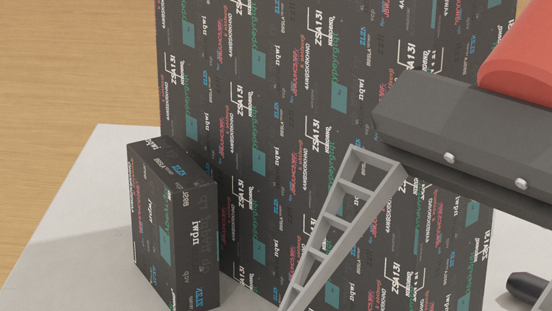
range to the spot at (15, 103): 269 cm
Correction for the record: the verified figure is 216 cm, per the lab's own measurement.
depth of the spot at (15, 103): 216 cm
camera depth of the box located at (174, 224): 47 cm
